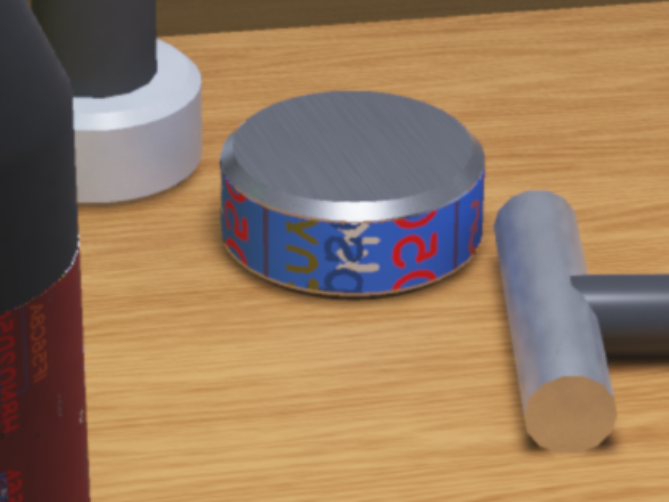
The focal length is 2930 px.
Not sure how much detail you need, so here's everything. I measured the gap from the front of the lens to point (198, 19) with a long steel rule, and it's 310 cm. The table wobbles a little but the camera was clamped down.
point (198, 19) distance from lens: 310 cm
